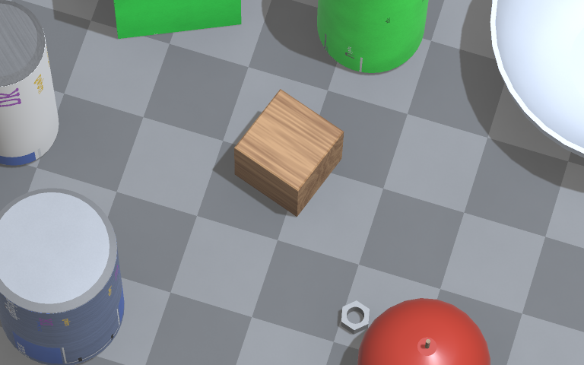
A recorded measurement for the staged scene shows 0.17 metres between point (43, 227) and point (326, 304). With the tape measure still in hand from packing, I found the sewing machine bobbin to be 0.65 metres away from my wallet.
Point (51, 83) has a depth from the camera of 1.5 metres.
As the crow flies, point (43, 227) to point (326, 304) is 0.17 metres.
